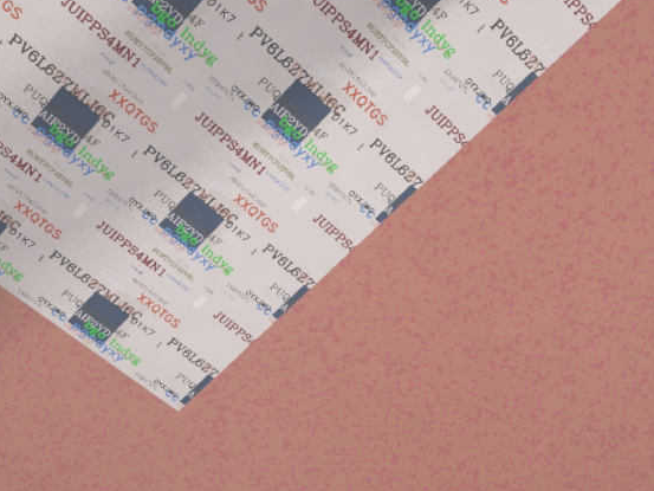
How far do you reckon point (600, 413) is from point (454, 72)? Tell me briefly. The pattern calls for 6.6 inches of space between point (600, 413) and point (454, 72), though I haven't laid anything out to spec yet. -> About 7.2 inches apart.
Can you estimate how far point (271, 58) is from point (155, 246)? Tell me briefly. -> ~3.7 inches
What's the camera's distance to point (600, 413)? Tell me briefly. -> About 14.2 inches from the camera.
